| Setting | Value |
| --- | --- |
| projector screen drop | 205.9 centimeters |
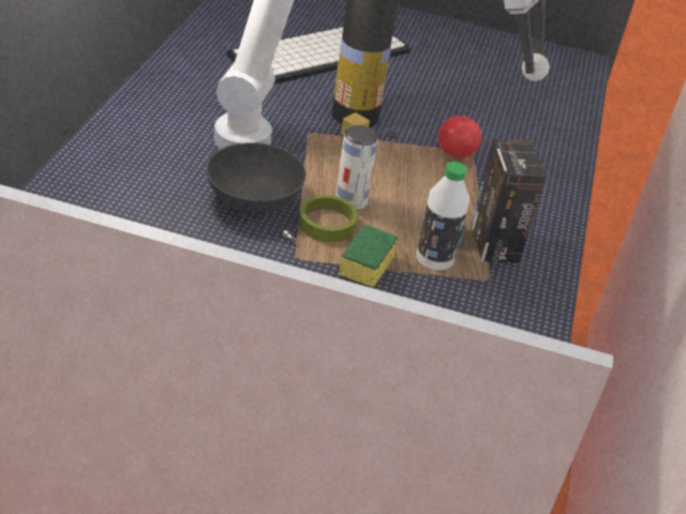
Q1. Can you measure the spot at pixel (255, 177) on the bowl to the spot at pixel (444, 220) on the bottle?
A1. 34.8 centimeters

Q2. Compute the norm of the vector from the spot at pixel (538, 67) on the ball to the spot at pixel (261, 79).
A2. 44.7 centimeters

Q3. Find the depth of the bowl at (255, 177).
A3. 160.3 centimeters

